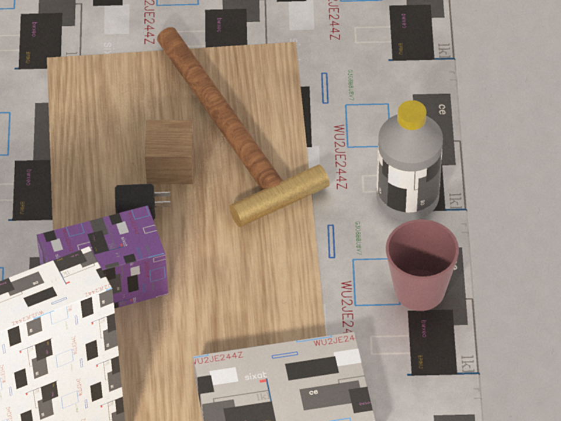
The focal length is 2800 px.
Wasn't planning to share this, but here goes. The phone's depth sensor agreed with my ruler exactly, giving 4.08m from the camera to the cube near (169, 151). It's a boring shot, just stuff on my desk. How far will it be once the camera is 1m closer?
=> 3.08m.
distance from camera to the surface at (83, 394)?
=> 3.72m.
